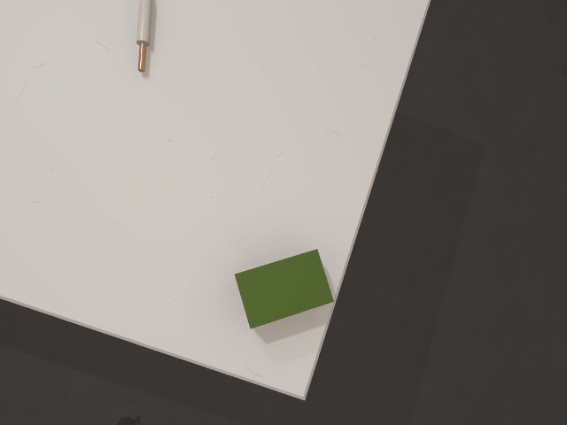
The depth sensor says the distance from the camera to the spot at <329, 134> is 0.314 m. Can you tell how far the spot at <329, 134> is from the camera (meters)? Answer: No need to estimate: it's 0.314 m.
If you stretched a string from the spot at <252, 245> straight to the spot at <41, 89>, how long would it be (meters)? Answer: Straight line: 0.18 m.
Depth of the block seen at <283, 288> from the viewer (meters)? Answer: 0.267 m.
